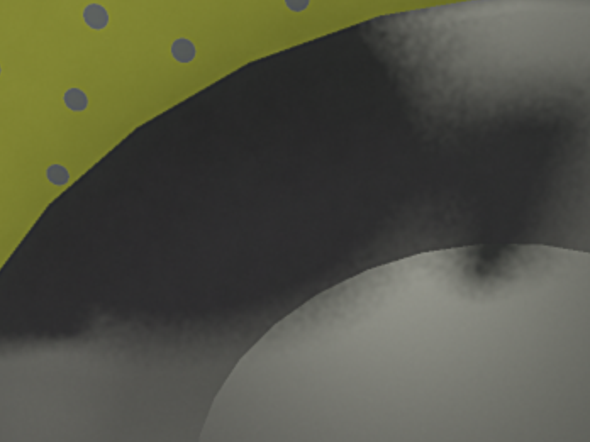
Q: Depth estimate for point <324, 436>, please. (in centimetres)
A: Approx. 16.5 centimetres.
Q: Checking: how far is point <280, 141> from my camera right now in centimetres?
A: Approx. 12 centimetres.
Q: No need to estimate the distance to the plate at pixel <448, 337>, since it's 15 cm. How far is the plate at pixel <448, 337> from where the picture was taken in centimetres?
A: 15 centimetres.
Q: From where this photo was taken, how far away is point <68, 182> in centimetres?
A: Approx. 14.1 centimetres.
